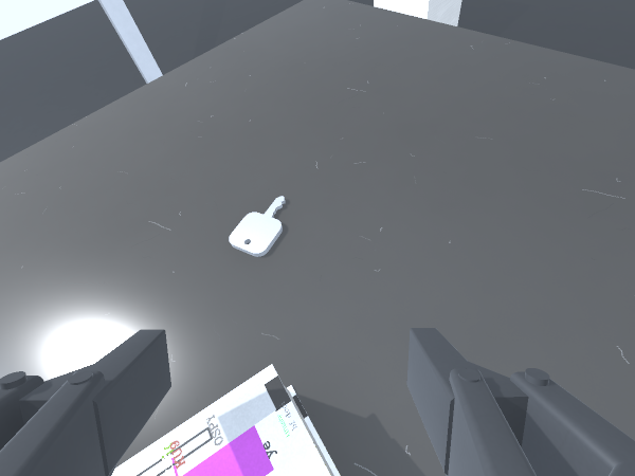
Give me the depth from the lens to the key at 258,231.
That's 20.2 cm.
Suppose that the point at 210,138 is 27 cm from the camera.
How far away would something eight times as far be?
That would be 216 cm.
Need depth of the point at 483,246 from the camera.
Depth: 17.6 cm.
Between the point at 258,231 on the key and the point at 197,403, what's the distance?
I get 9.6 cm.
